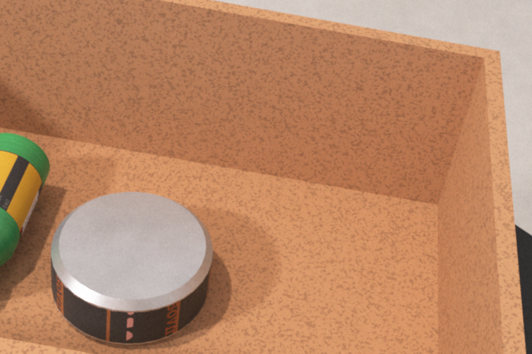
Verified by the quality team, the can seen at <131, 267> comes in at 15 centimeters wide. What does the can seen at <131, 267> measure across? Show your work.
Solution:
Physical size = 15.0 cm (given)
So the width is 15.0 cm.
